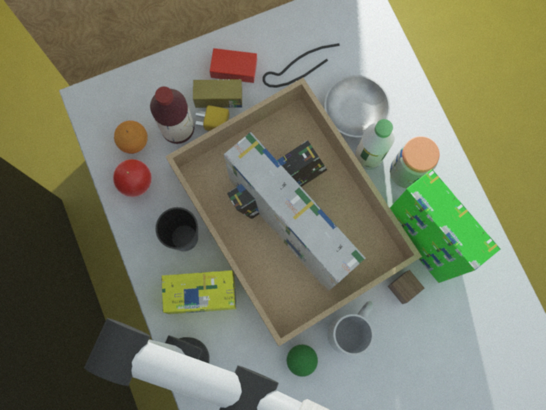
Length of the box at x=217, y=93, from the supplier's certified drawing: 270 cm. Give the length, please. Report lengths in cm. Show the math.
270 cm can't be right, so I'll go by the picture.
Depth ≈ 122.8 cm
Endpoints: (193, 93), (242, 93)
Apparent span = 242 − 193 = 49 px
Focal length ≈ 640 px
Real span = depth × apparent span / focal length = 122.8 × 49 / 640 = 9.4 cm
